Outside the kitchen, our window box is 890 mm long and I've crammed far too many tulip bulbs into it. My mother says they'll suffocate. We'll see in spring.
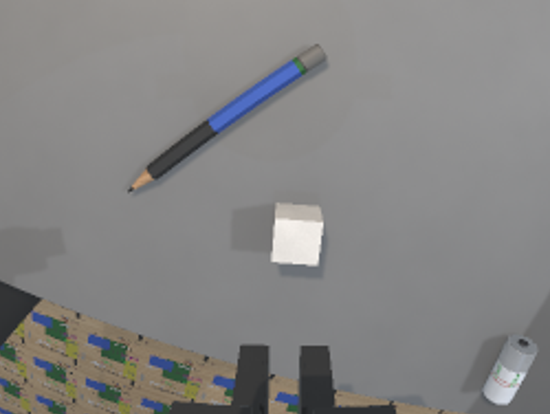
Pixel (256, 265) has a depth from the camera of 247 mm.
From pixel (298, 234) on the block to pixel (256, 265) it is 47 mm.
